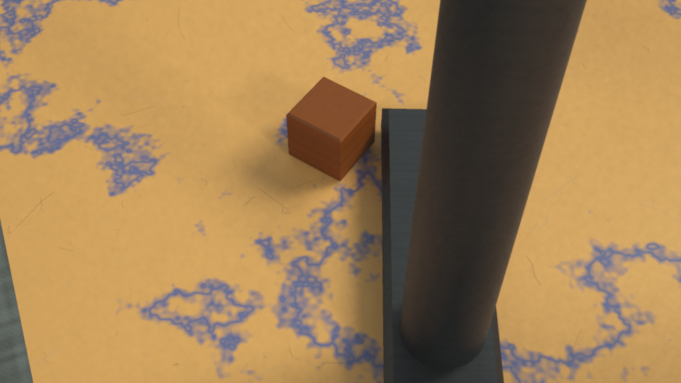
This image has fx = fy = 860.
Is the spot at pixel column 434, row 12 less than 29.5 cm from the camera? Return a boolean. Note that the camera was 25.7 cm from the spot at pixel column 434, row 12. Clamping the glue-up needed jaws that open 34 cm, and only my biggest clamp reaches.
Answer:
True.
